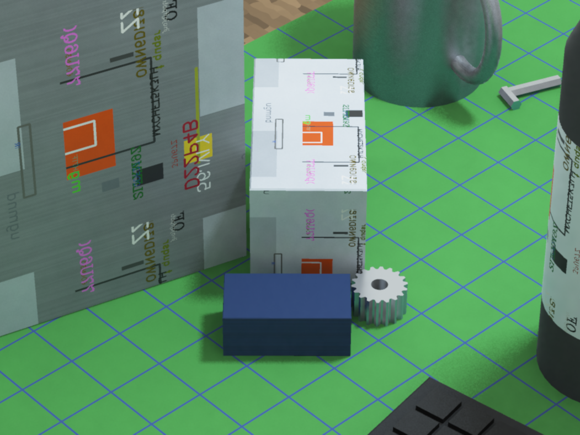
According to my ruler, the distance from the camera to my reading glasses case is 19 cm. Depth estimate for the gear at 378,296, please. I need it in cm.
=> 115.9 cm.
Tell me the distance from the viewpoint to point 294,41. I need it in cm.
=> 137.2 cm.
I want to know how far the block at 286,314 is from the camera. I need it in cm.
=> 113.4 cm.
